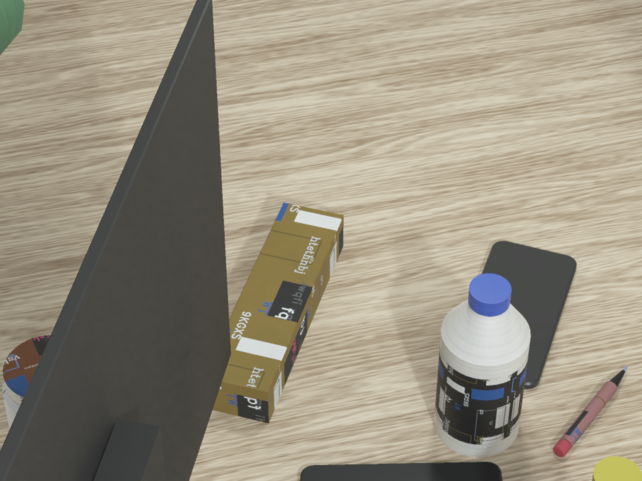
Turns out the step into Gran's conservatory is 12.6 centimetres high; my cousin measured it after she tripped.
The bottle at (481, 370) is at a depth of 123 centimetres.
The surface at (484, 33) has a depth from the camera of 166.8 centimetres.
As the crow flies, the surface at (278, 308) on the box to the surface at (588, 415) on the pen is 25.4 centimetres.
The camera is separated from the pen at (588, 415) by 131.5 centimetres.
